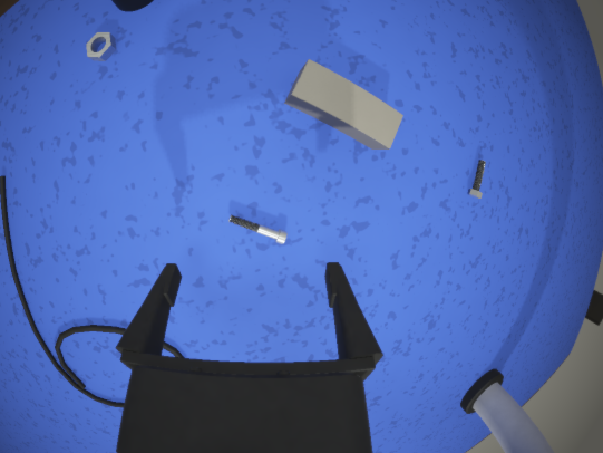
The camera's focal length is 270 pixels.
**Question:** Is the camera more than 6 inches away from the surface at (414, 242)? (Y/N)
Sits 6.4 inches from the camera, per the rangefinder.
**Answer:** Y

